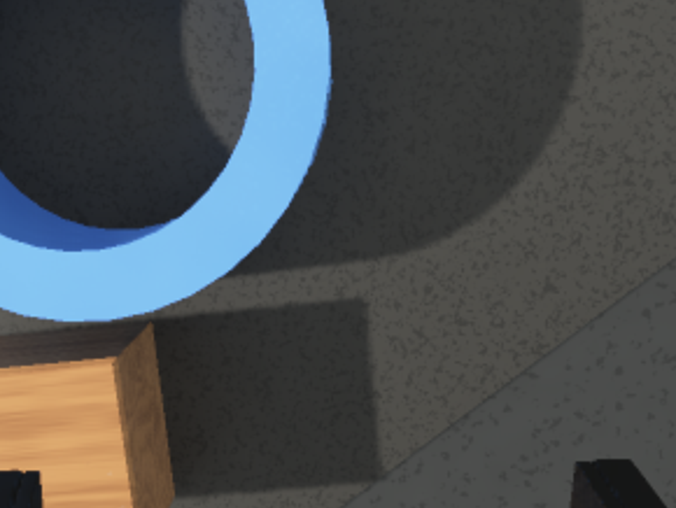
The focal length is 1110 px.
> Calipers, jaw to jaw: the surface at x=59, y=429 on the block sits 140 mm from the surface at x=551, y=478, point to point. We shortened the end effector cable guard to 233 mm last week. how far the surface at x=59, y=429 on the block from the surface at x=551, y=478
140 mm.
